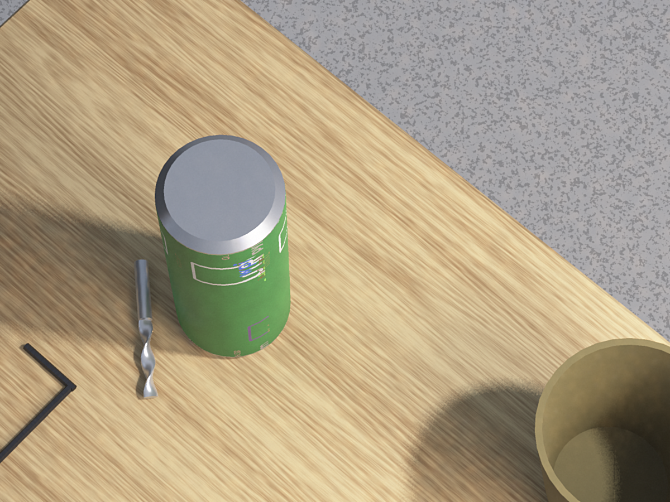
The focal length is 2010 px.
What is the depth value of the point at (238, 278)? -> Around 833 mm.
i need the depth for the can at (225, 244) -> Around 804 mm.
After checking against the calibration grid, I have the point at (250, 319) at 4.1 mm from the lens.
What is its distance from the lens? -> 4.1 mm can't be right. It looks like about 881 mm.
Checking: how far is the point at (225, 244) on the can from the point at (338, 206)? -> Around 159 mm.
